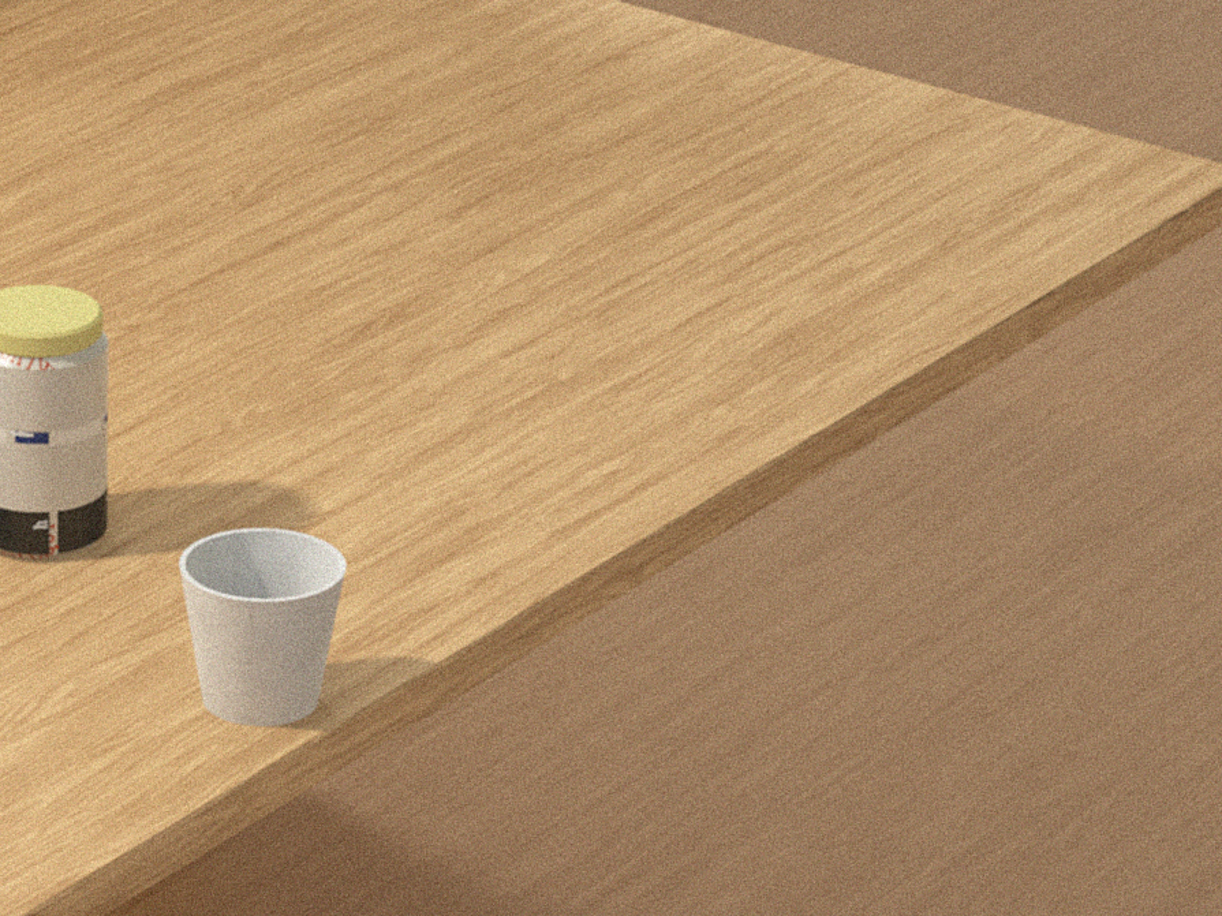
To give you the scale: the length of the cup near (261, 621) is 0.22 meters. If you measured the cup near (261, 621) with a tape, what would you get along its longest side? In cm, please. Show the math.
Real span ≈ 22.0 cm, as given
So the length is 22.0 cm.
